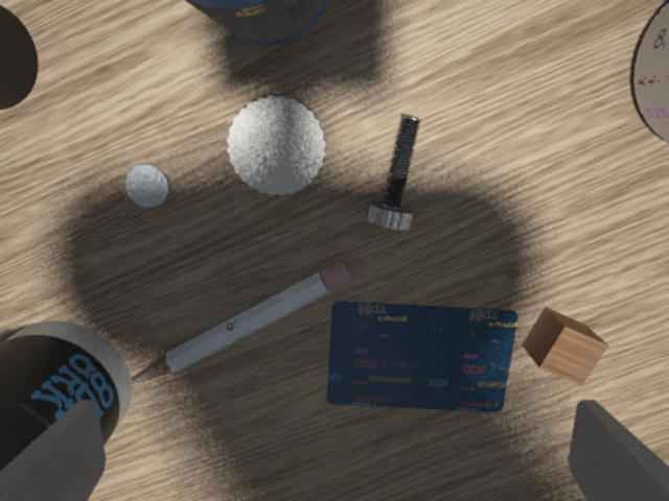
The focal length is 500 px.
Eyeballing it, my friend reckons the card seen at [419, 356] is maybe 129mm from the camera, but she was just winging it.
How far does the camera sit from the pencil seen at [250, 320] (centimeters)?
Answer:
That's 22.1 cm.
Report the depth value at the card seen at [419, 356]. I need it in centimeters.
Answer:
It's 23.6 cm away.
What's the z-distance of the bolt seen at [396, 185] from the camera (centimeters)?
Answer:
Its depth is about 20.1 cm.
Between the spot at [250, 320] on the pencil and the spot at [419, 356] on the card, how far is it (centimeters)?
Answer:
About 8.1 cm apart.
